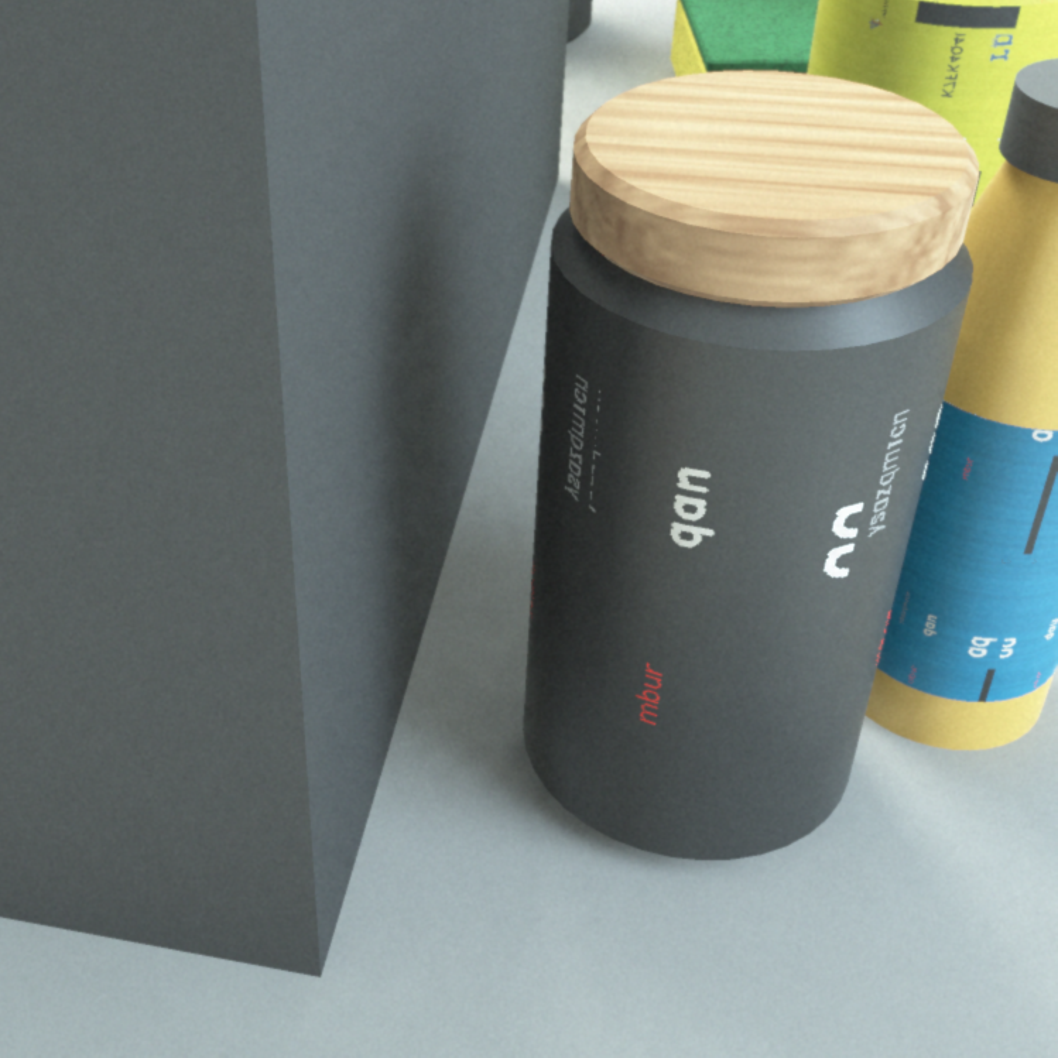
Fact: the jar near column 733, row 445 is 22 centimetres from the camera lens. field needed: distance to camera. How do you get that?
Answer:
Depth ≈ 22.0 cm (your figure)
Answer: 22.0 cm
